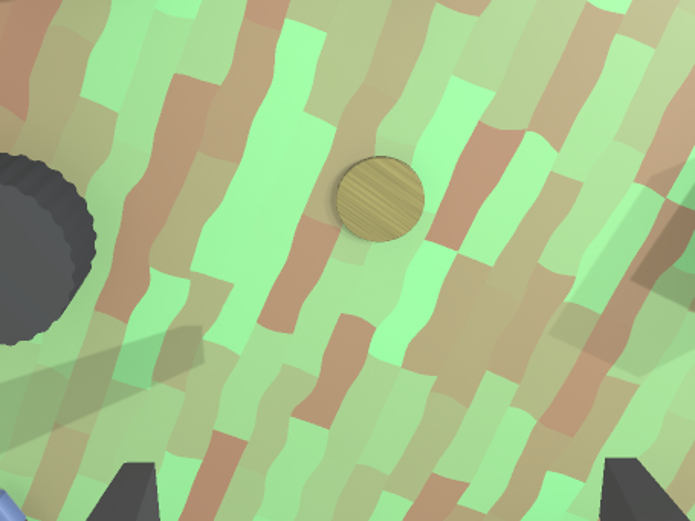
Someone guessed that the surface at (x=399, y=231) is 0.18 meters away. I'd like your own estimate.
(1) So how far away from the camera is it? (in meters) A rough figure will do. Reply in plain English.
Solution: Its depth is about 0.22 meters.
